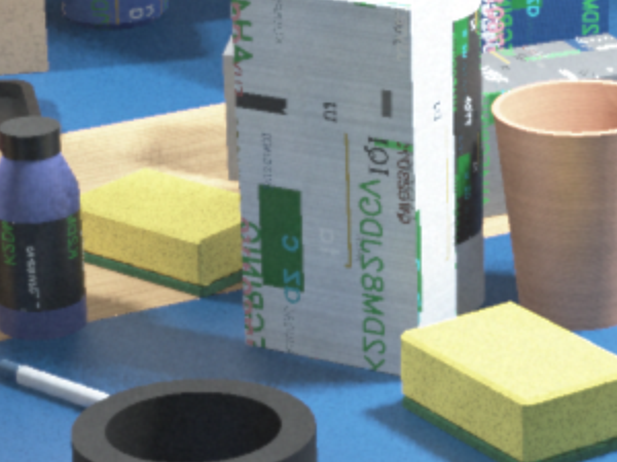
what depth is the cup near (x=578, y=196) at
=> 5.3 feet from the camera.
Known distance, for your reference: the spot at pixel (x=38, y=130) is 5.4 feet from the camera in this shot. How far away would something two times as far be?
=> That comes to 10.8 feet.
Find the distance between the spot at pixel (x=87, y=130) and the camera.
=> 6.4 feet.
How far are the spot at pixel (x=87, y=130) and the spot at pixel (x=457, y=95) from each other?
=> 1.3 feet
